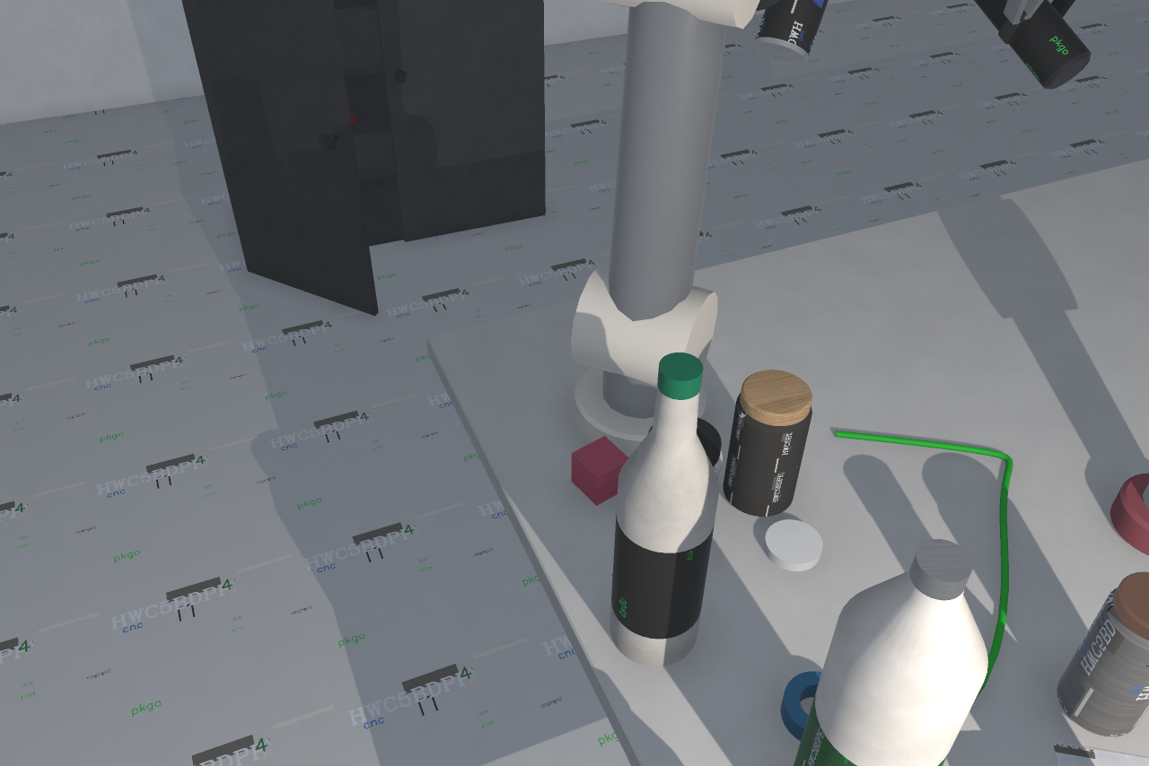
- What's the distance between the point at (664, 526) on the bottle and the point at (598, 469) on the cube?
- Approximately 238 millimeters
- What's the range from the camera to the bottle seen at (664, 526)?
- Approximately 748 millimeters
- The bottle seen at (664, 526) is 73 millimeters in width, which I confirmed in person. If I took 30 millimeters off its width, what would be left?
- 43 millimeters
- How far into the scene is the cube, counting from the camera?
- Approximately 985 millimeters
